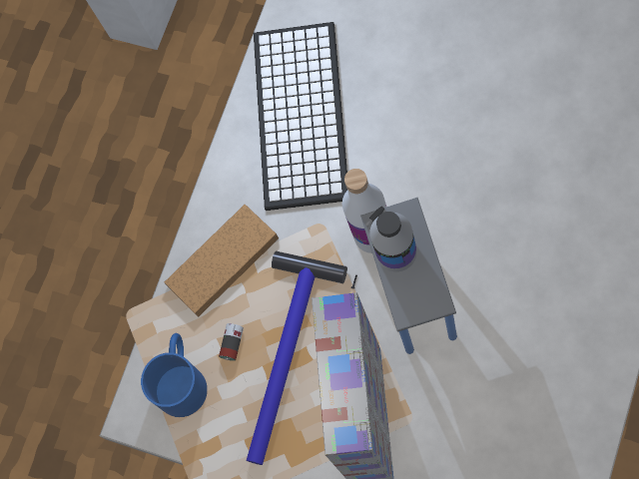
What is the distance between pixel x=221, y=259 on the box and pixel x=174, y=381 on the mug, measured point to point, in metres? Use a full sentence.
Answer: Going straight from pixel x=221, y=259 on the box to pixel x=174, y=381 on the mug covers 0.19 metres.
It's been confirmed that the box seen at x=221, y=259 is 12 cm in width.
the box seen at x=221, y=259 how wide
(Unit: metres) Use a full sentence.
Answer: The box seen at x=221, y=259 measures 0.12 metres across.
